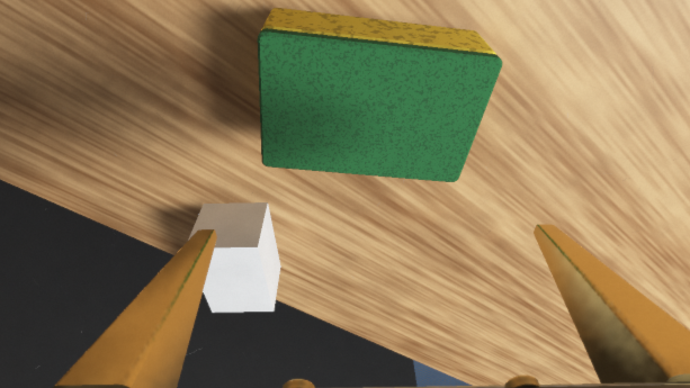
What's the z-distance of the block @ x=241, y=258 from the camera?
21.3 cm

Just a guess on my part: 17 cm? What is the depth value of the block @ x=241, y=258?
21.3 cm

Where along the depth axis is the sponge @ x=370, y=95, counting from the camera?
15.1 cm

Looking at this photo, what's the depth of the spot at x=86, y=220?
47.1 cm

